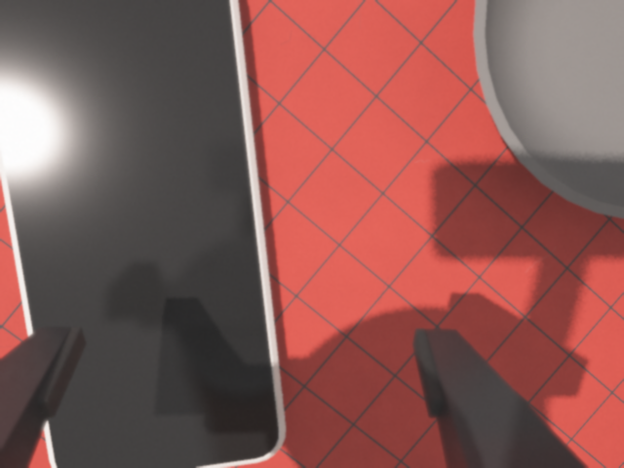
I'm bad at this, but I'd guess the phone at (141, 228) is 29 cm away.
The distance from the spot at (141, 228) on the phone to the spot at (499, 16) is 11 cm.
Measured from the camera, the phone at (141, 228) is 15 cm away.
